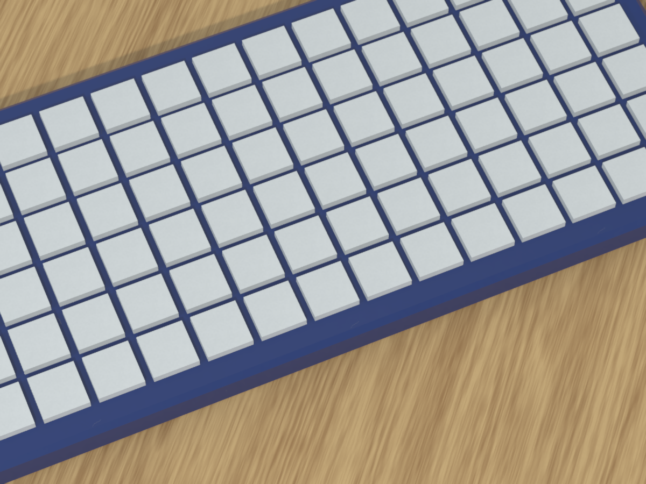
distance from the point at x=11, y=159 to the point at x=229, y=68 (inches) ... 3.3
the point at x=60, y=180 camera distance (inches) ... 30.1
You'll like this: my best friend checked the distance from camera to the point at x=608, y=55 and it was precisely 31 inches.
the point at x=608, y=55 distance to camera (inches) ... 31
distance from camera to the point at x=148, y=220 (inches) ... 29.7
